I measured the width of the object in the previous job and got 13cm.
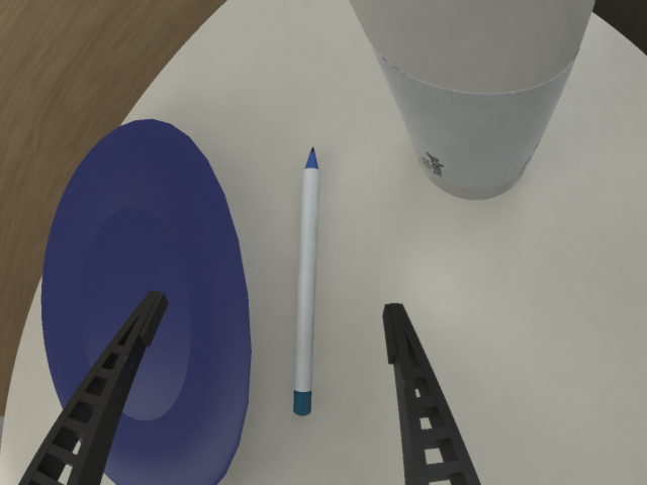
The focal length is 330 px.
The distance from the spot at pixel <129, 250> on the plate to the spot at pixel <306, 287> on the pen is 12.6cm.
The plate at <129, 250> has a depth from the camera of 17.6cm.
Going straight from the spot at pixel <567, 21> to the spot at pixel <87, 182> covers 26.5cm.
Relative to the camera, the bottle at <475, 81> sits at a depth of 4.2cm.
